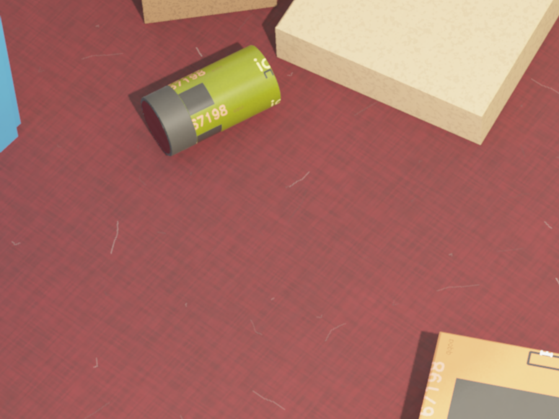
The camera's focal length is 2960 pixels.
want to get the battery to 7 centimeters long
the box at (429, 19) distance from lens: 119 centimeters
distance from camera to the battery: 117 centimeters
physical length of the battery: 5 centimeters
